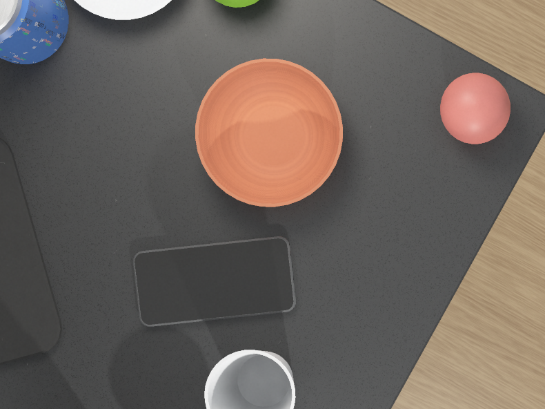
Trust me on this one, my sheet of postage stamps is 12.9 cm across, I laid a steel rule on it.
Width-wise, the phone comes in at 7.3 cm.
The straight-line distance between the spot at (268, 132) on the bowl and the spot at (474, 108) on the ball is 20.8 cm.
